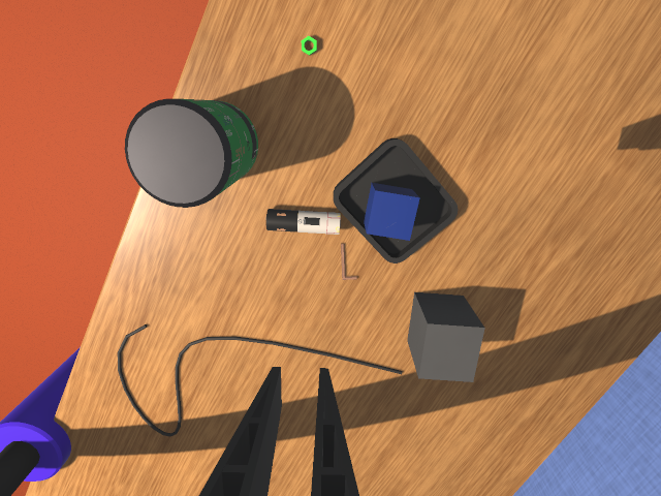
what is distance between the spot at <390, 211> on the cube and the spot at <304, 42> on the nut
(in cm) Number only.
16.1
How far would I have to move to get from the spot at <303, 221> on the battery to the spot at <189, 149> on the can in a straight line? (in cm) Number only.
13.5
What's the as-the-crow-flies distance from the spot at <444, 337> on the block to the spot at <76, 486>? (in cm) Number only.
50.8
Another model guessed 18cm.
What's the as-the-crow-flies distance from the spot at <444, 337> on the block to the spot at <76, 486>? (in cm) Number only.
50.8
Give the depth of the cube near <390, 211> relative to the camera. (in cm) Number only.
36
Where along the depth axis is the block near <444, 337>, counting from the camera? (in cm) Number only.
37.2
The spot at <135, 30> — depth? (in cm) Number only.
114
